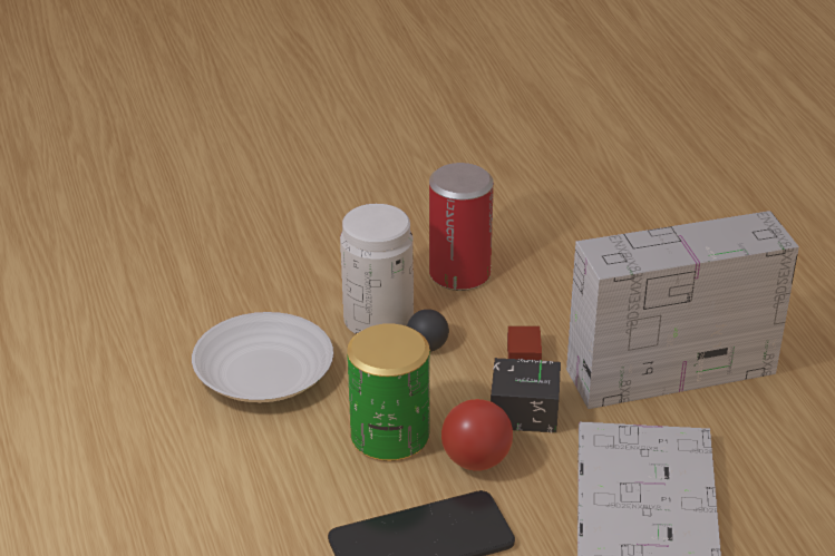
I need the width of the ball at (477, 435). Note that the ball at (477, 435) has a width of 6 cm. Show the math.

Actual size = 6.0 cm (given)
So the width is 6.0 cm.
